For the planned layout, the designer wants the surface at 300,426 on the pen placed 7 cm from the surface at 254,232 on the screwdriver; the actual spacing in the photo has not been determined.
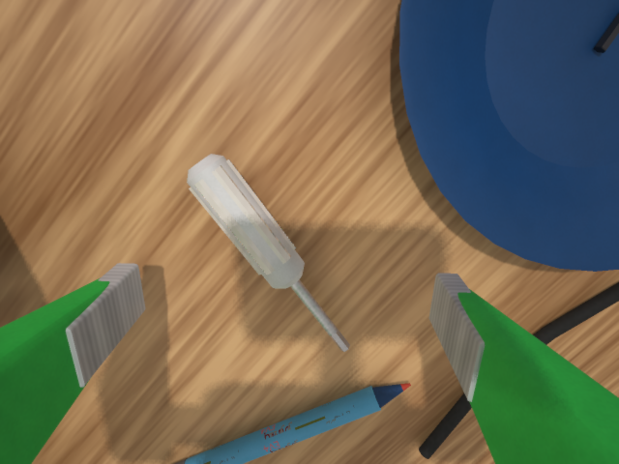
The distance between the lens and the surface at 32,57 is 12 cm.
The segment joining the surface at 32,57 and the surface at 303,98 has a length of 9 cm.
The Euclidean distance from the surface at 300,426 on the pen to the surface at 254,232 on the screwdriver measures 10 cm.
